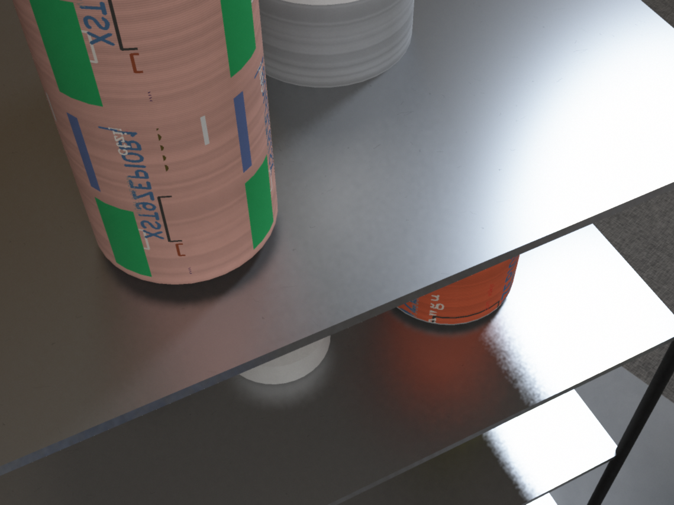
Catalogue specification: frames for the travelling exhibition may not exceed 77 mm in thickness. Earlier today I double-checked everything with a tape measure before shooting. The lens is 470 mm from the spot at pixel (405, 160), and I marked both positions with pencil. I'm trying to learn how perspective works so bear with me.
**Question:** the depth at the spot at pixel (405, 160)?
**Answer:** The stated value is 470 mm.

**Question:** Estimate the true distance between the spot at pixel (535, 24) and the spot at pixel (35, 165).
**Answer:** I get 302 mm.

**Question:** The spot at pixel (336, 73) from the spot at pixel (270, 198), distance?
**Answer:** 117 mm

